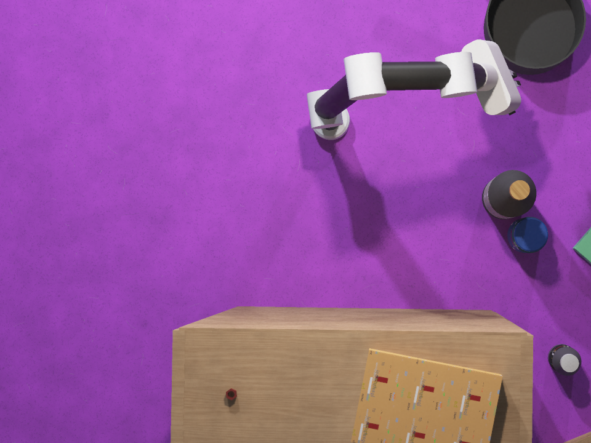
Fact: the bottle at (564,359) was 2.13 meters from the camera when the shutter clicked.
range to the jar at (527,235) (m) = 2.13
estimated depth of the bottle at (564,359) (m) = 2.13
